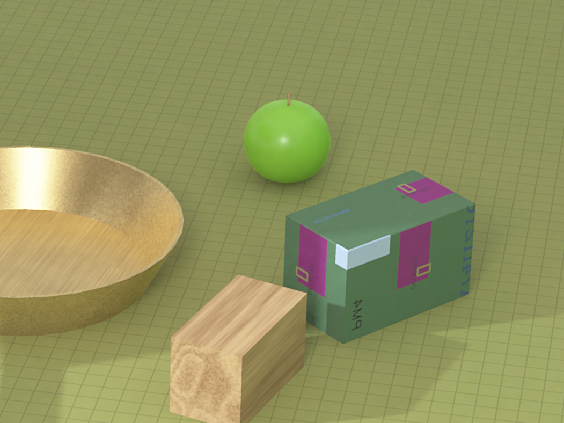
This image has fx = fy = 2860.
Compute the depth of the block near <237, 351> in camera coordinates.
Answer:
1.93 m
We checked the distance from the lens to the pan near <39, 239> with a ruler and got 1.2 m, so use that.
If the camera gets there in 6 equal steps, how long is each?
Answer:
0.2 m
